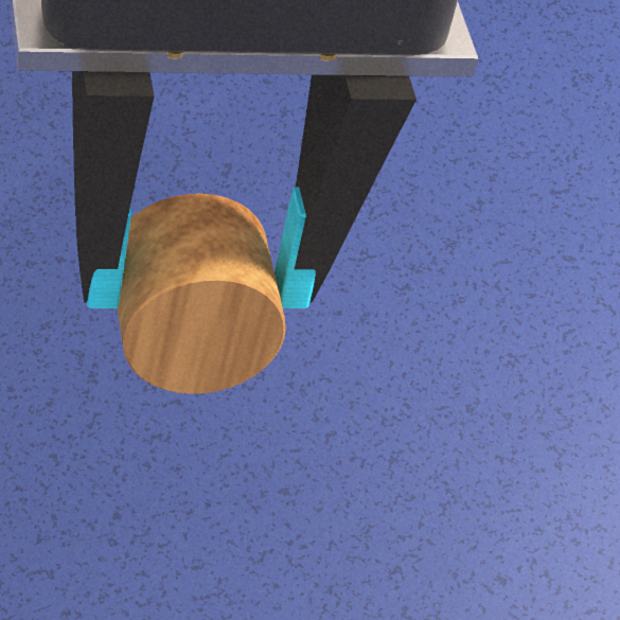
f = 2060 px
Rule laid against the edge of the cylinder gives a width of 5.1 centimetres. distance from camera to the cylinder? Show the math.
Real span ≈ 5.1 cm (given)
Edge pixels: (119, 306), (276, 280)
Span in pixels = √((276 − 119)² + (306 − 280)²) = 159 px
Distance = focal length × real span / span in pixels = 2060 × 5.1 / 159 = 66.1 cm
